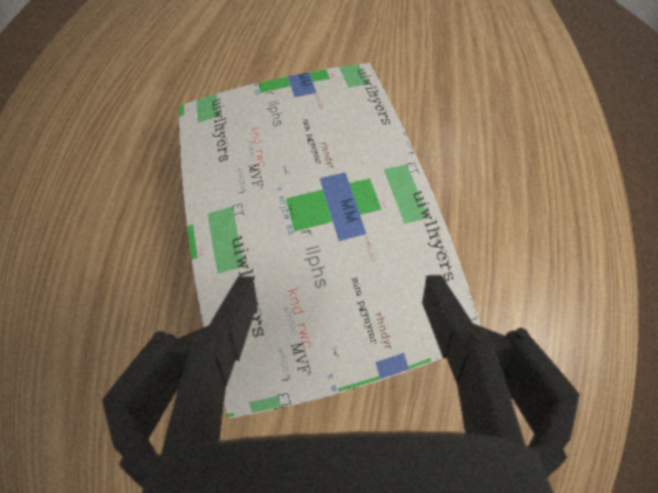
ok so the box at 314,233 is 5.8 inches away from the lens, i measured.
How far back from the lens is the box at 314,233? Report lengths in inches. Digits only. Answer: 5.8
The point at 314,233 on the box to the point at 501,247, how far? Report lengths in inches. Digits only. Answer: 4.8
